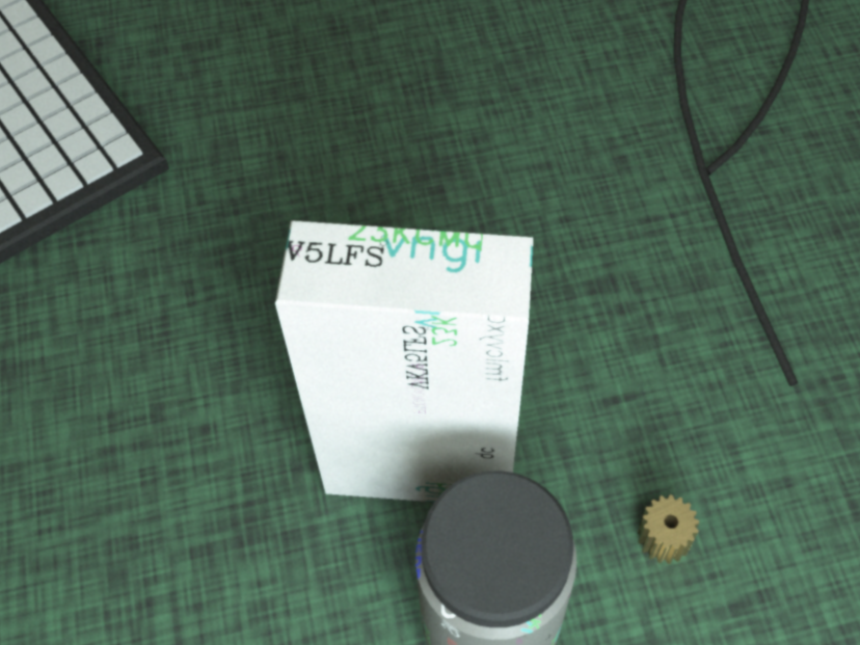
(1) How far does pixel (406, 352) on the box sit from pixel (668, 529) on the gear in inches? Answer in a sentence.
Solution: The vector from pixel (668, 529) on the gear to pixel (406, 352) on the box has a length of 7.2 inches.
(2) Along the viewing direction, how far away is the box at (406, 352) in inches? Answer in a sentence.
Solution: The box at (406, 352) sits 17.9 inches from the camera.
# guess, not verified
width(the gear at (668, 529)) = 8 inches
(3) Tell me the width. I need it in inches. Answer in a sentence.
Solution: The width of the gear at (668, 529) is 1 inch.
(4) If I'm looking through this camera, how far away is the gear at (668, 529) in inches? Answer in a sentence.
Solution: In camera coordinates, the gear at (668, 529) has a depth of 22.1 inches.
